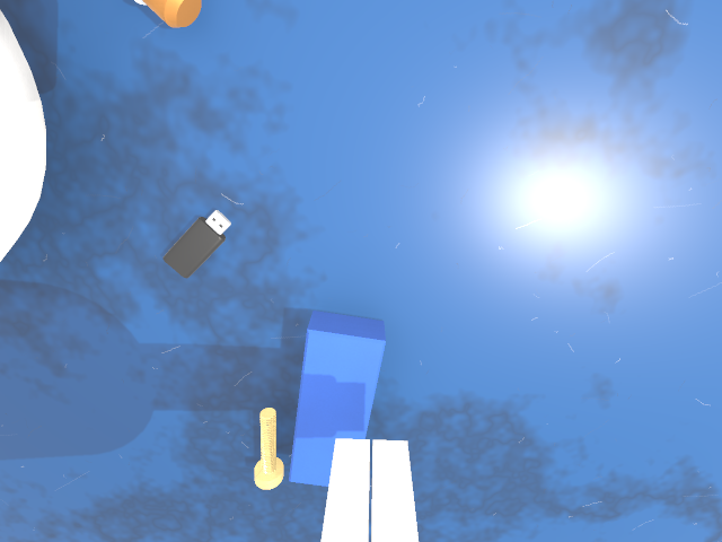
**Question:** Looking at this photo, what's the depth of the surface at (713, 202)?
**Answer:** Roughly 14.1 centimetres.

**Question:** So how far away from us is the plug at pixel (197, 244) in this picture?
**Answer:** Roughly 14.5 centimetres.

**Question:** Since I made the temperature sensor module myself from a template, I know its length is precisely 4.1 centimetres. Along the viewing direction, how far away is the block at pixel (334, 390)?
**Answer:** Roughly 15.1 centimetres.

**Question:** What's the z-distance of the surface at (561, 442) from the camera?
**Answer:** Roughly 18.4 centimetres.

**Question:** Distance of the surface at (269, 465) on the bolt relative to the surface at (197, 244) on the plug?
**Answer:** Roughly 11.9 centimetres.

